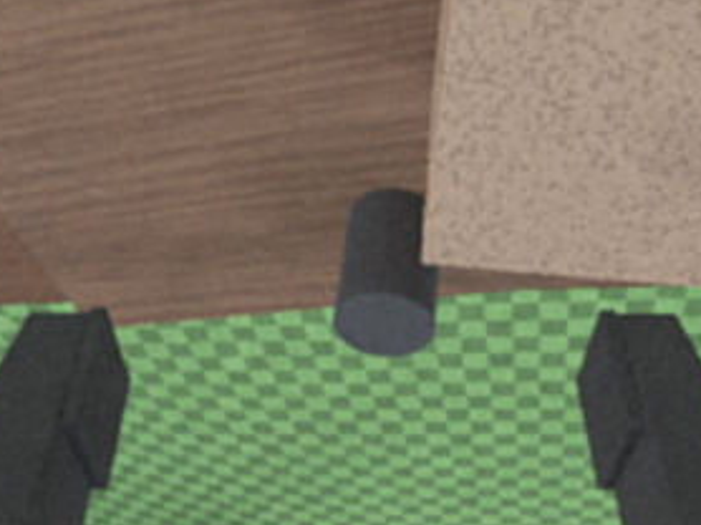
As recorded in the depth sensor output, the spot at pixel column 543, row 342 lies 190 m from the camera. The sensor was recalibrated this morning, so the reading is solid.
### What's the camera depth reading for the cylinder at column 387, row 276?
29.9 cm.

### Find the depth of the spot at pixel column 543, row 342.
That 190 m doesn't fit this picture. I'd estimate 191.5 cm.

